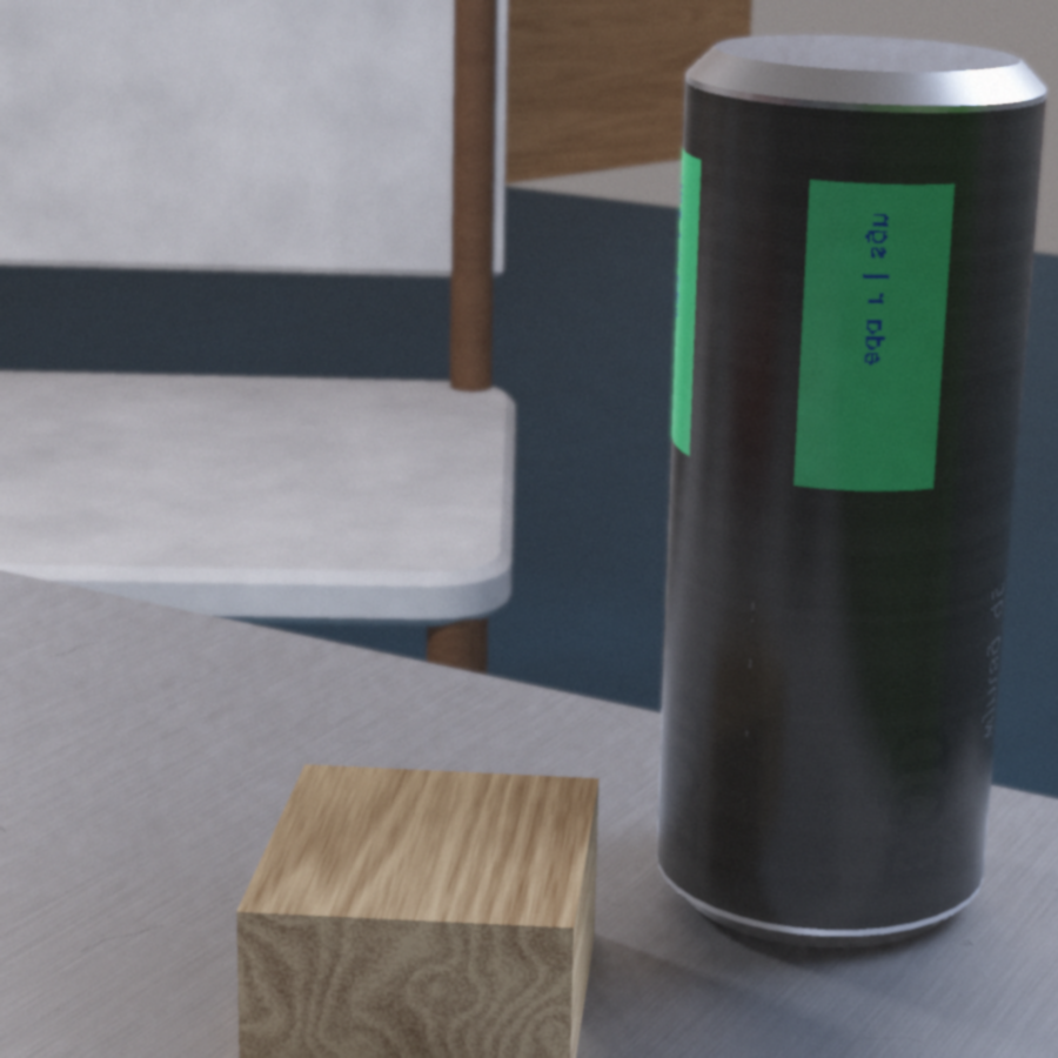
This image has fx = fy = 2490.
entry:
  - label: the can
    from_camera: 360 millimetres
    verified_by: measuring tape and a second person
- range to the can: 360 millimetres.
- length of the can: 139 millimetres.
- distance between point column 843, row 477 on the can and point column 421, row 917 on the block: 87 millimetres.
